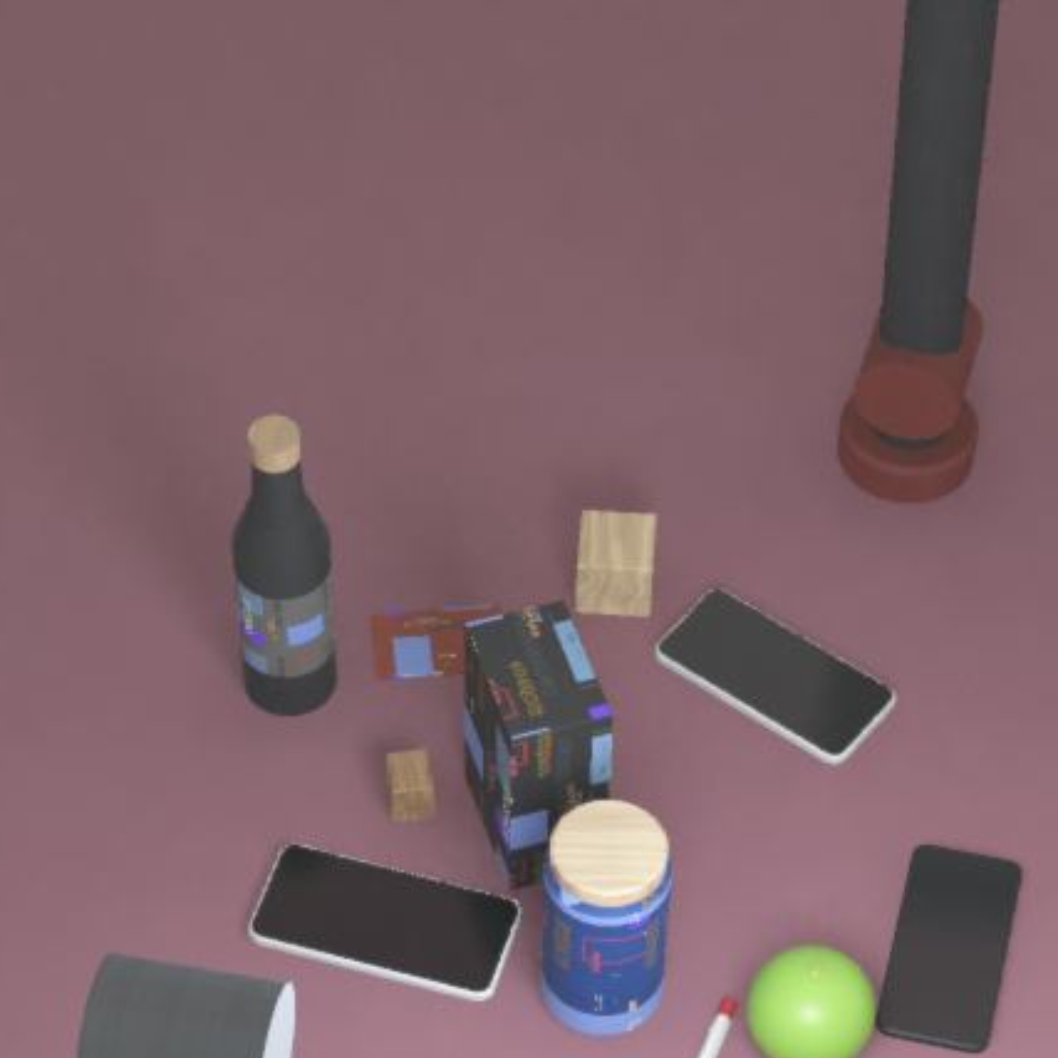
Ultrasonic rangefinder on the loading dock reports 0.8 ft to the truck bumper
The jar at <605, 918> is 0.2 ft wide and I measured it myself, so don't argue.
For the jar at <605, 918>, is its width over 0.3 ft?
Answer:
Nope.
